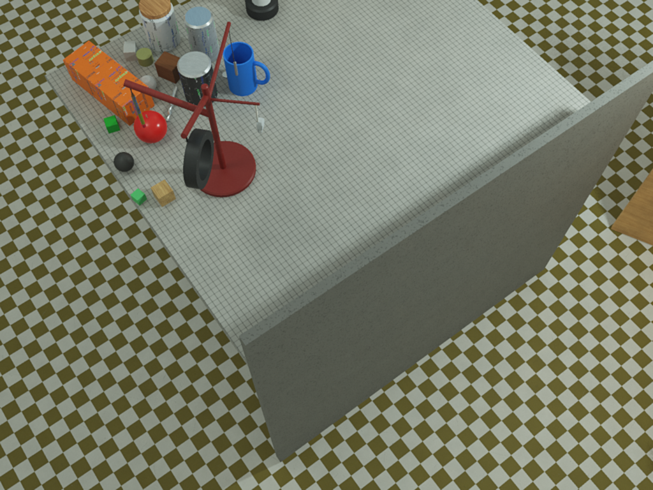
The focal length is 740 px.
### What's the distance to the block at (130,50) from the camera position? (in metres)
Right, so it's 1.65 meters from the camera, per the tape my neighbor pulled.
1.65 meters

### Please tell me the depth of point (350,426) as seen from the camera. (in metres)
1.99 meters

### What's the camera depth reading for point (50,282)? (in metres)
2.19 meters

